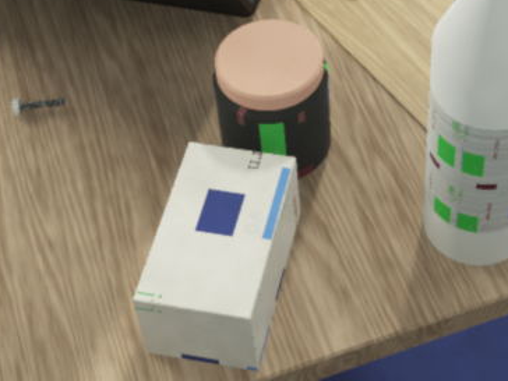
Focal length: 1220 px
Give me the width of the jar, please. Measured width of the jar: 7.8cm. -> The width across the jar works out to 7.8cm.
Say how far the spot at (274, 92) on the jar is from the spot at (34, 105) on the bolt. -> As the crow flies, the spot at (274, 92) on the jar to the spot at (34, 105) on the bolt is 22.4cm.
